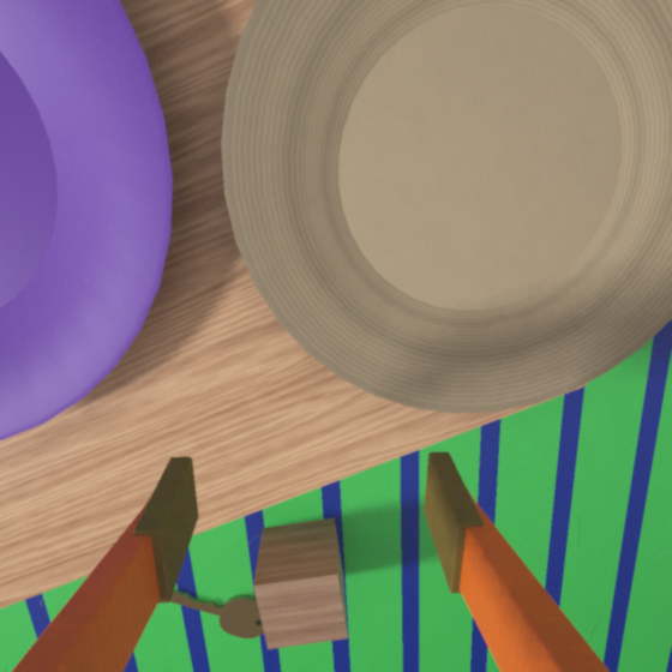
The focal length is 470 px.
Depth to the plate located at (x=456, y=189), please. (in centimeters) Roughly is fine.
About 19 cm.

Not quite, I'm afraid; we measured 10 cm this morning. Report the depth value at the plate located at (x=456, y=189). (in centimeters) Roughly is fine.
10 cm.

